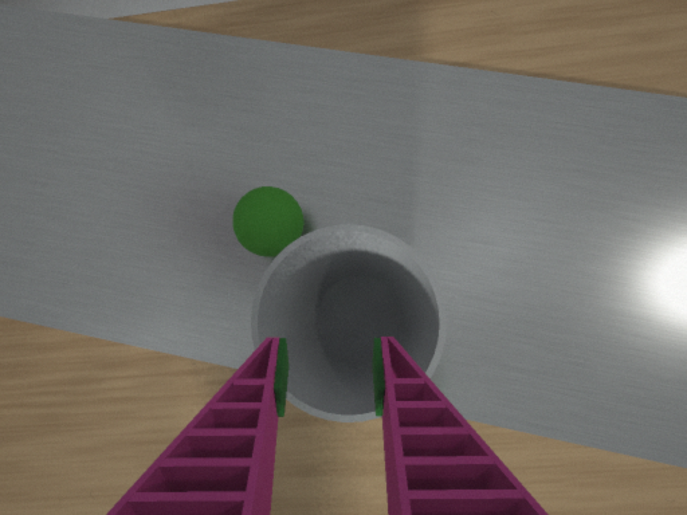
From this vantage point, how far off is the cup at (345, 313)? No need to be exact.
About 30 cm.

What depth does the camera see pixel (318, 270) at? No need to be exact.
About 26 cm.

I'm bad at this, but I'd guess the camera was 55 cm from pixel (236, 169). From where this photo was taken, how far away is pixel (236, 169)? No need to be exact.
About 32 cm.

